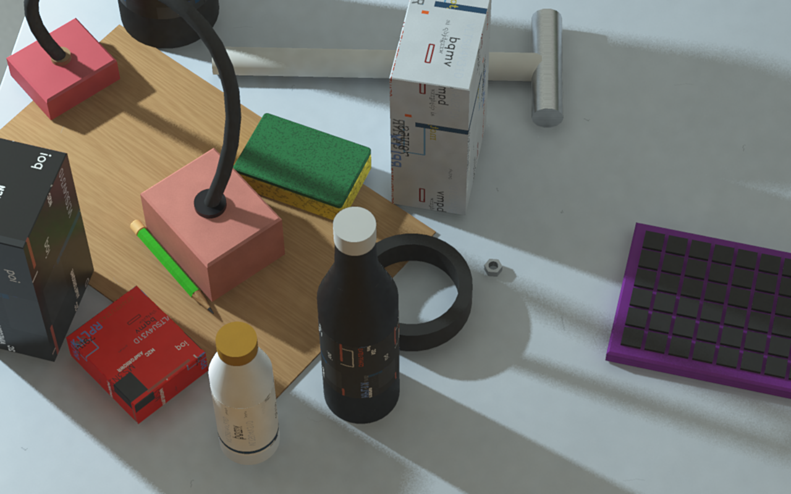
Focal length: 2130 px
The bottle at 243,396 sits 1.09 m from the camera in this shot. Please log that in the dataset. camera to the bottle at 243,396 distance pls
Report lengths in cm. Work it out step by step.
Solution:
Distance = 109.0 cm (given)
No estimate is needed, so the answer is 109.0 cm.
